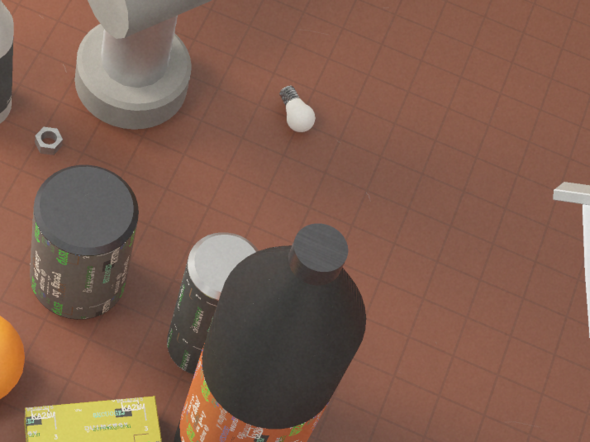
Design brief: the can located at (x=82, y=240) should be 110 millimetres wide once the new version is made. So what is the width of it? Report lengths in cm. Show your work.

Distance from the camera ≈ 98.8 cm
Opposite edges: (31, 239), (132, 245)
Apparent size = √((132 − 31)² + (245 − 239)²) = 101 px
Focal length ≈ 1400 px
True size = distance from the camera × apparent size ÷ focal length = 98.8 × 101 ÷ 1400 = 7.1 cm
